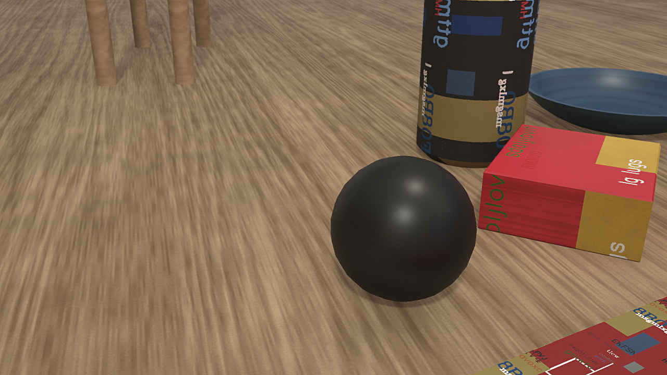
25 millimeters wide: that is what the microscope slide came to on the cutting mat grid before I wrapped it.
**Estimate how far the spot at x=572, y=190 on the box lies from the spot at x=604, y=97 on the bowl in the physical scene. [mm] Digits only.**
262

